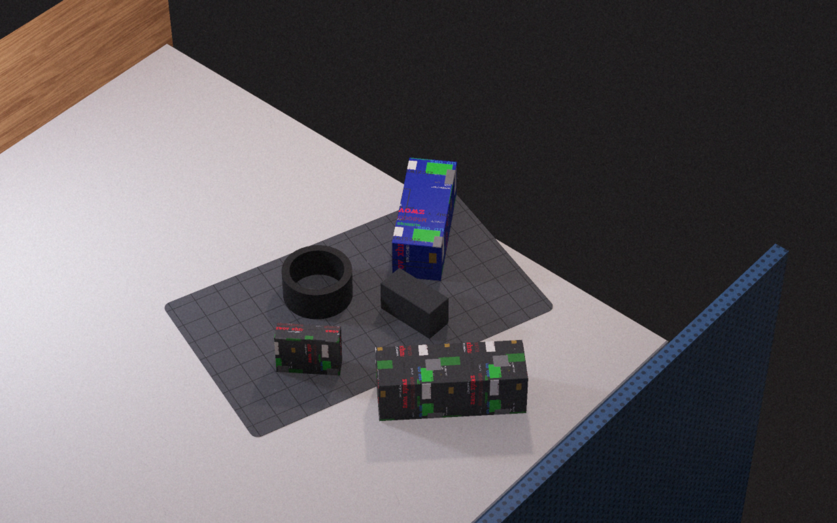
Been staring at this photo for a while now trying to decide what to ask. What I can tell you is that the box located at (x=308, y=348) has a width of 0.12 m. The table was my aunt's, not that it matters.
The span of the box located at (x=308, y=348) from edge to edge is 0.12 m.
